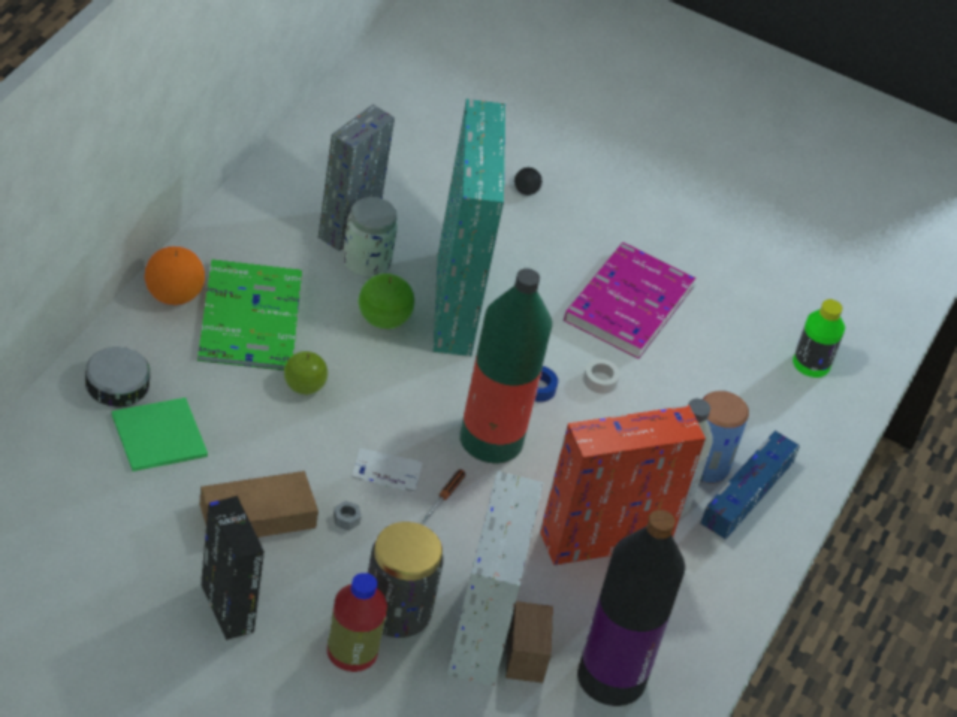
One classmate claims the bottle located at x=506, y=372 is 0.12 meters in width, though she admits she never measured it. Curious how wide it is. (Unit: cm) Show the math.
Depth ≈ 296.8 cm
Edge pixels: (476, 358), (541, 372)
Span in the image = sqrt((541 - 476)^2 + (372 - 358)^2) = 66 px
Focal length ≈ 2300 px
Physical span = depth * span in the image / focal length = 296.8 * 66 / 2300 = 8.5 cm
